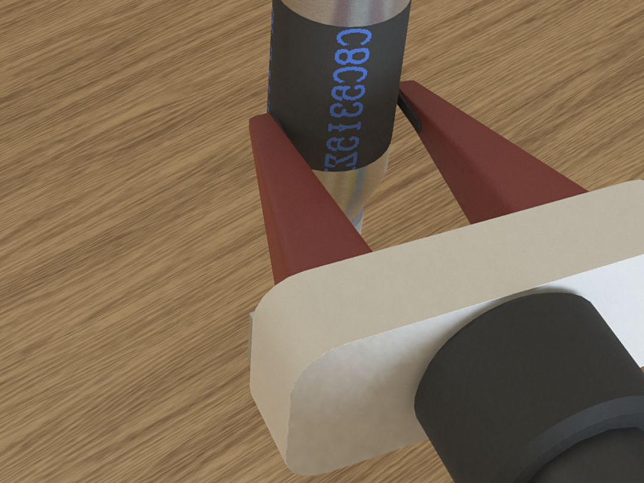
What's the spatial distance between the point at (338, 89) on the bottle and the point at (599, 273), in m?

About 0.102 meters.

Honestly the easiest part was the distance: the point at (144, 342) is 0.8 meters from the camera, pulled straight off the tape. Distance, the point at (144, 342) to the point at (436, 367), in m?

About 0.477 meters.

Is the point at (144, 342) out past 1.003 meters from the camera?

Nope.

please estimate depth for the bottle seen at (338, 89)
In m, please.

About 0.405 meters.

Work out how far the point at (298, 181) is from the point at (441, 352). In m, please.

About 0.08 meters.

